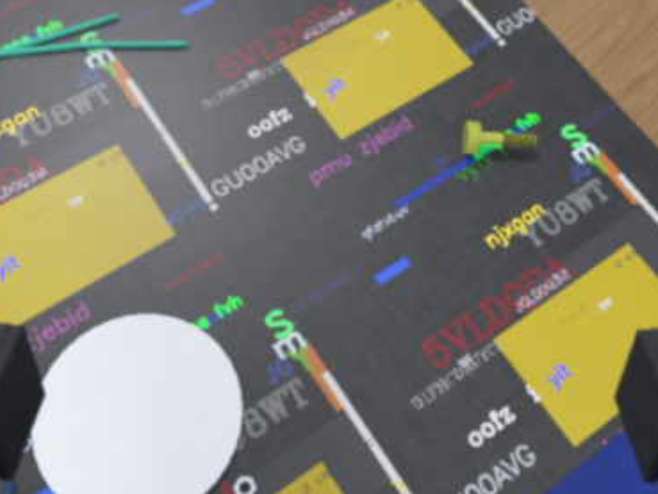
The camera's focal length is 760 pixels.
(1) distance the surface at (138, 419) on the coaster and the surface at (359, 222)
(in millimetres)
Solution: 161mm
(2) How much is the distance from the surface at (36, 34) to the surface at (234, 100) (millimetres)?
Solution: 134mm
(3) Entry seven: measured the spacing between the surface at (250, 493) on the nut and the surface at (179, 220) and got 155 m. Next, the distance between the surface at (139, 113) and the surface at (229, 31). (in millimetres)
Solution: 81mm
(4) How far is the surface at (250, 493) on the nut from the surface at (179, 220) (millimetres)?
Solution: It looks closer to 155mm, so I'd double-check that 155 m.
